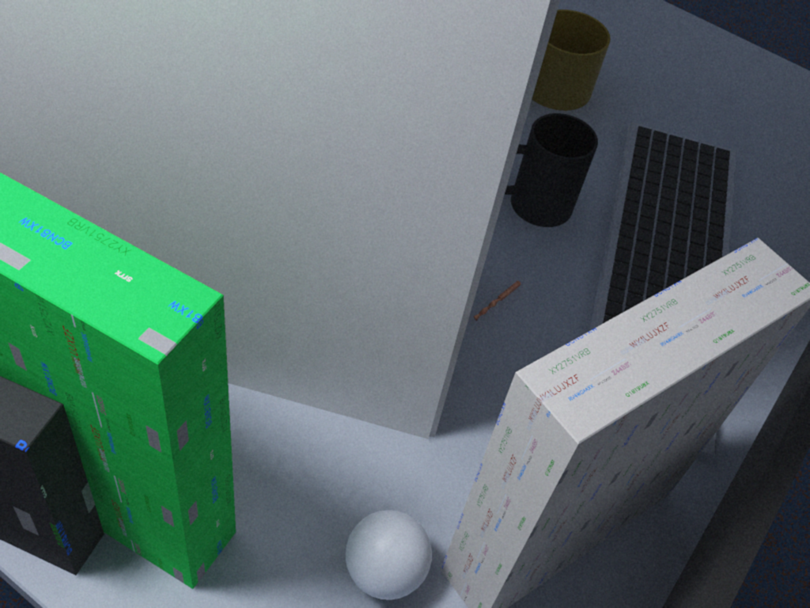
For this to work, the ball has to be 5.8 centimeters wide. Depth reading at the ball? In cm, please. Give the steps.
True size ~ 6.5 cm
Edge pixels: (357, 586), (419, 523)
Size in pixels = sqrt((419 - 357)**2 + (586 - 523)**2) = 88 px
Focal length ~ 920 px
Depth = focal length * true size / size in pixels = 920 * 6.5 / 88 = 68.0 cm
